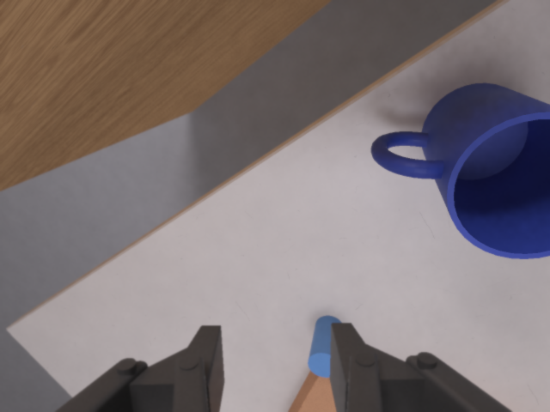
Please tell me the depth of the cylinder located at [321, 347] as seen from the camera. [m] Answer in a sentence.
Relative to the camera, the cylinder located at [321, 347] sits at a depth of 0.336 m.

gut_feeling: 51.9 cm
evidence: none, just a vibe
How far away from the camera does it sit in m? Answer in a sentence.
The distance between the lens and the cylinder located at [321, 347] is 0.336 m.

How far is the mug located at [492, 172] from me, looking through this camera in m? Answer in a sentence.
The camera is separated from the mug located at [492, 172] by 0.284 m.

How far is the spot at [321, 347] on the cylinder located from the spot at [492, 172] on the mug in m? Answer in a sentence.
The spot at [321, 347] on the cylinder and the spot at [492, 172] on the mug are 0.197 m apart.

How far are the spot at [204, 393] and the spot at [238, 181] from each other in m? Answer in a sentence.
A string stretched from the spot at [204, 393] to the spot at [238, 181] would measure 0.263 m.

